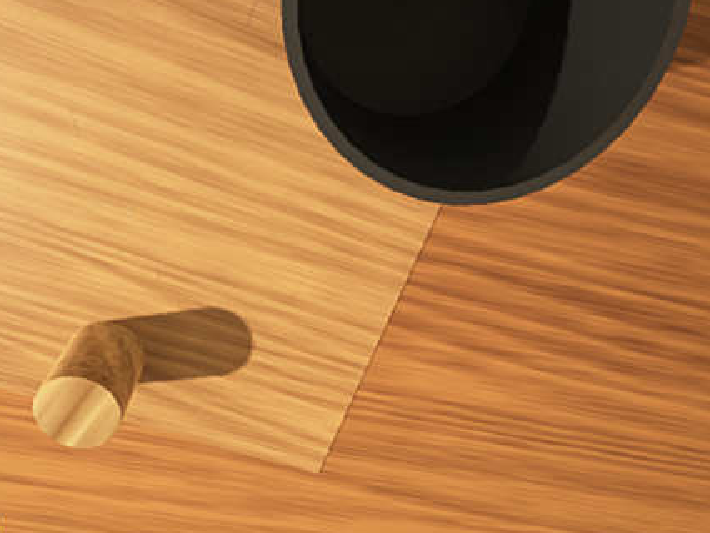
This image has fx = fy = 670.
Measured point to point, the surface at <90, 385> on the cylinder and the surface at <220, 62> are 11 cm apart.
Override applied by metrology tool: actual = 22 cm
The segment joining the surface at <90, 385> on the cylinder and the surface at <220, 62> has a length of 22 cm.
